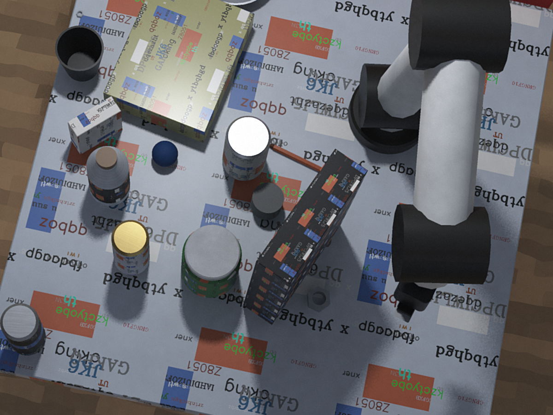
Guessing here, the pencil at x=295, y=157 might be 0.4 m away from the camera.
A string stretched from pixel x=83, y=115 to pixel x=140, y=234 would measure 0.2 m.
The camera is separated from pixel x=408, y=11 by 2.3 m.
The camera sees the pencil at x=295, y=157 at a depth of 2.2 m.
